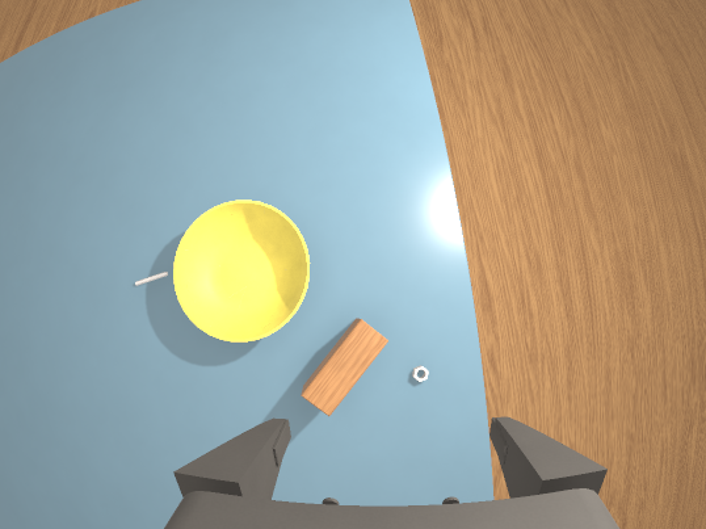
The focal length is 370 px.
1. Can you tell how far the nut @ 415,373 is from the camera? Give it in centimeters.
39.8 centimetres
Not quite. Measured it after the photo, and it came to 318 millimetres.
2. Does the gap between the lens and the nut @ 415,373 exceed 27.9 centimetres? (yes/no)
Yes
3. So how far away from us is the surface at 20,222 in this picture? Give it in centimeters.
30.7 centimetres
